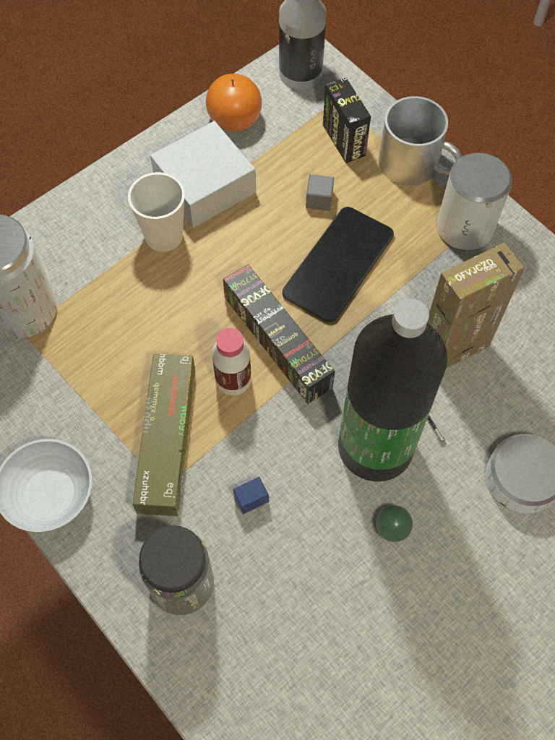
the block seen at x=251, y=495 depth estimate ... 103 cm
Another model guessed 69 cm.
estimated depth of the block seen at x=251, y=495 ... 103 cm
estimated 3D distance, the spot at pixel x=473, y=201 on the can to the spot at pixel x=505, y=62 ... 162 cm
